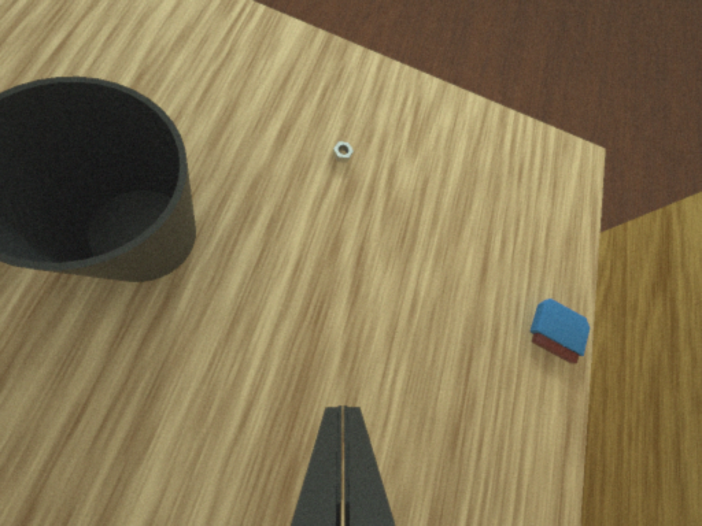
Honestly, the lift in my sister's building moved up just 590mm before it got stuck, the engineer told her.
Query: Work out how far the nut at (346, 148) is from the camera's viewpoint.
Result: Its depth is about 260mm.
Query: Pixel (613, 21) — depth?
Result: 1795mm.
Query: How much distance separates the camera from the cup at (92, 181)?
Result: Looks like 199mm.
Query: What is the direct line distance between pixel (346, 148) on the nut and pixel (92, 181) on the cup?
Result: Around 162mm, point to point.
